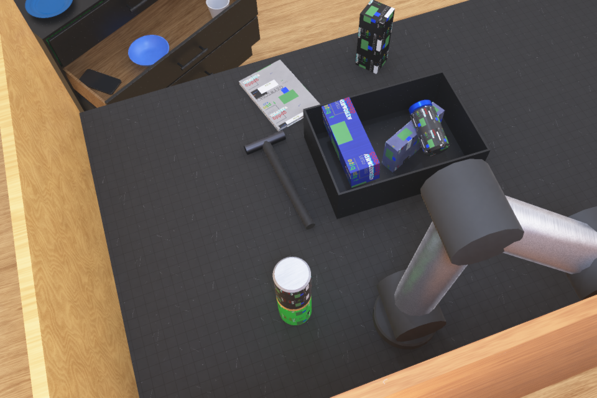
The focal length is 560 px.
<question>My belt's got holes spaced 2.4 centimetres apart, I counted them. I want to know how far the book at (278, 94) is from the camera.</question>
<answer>156 centimetres</answer>
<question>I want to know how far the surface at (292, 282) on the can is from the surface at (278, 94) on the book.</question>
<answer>66.5 centimetres</answer>
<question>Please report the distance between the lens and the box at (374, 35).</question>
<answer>148.7 centimetres</answer>
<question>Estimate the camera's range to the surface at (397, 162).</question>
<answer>141 centimetres</answer>
